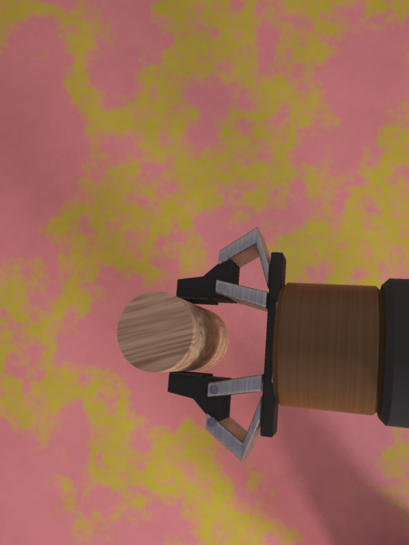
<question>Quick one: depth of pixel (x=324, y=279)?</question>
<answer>approx. 51.6 cm</answer>
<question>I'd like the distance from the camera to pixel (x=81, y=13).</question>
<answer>approx. 53.4 cm</answer>
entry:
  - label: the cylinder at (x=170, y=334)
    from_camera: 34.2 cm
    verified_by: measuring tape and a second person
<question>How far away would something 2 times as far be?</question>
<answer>68.4 cm</answer>
